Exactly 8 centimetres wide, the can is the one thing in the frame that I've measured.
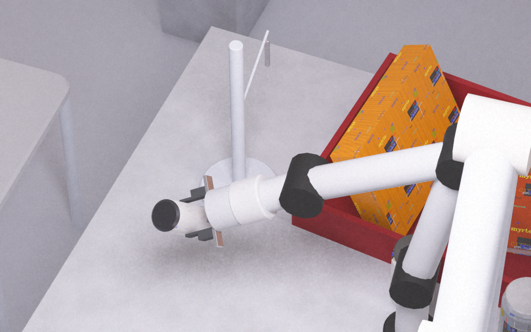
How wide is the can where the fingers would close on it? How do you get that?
True size ≈ 8.0 cm (as stated)
Answer: 8.0 cm
